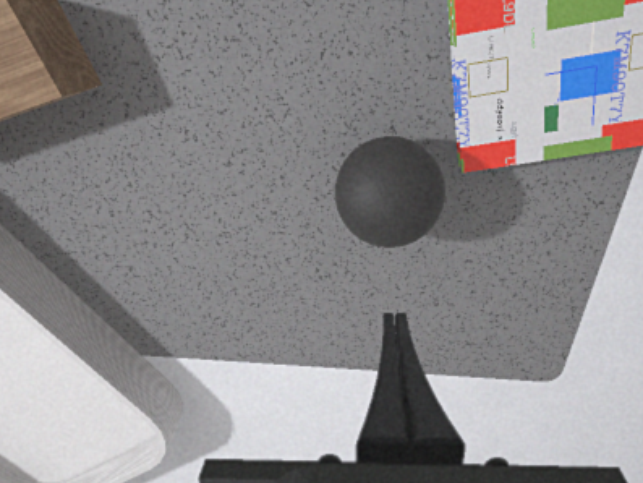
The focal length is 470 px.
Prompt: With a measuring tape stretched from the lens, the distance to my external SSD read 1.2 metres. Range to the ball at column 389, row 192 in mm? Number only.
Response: 249

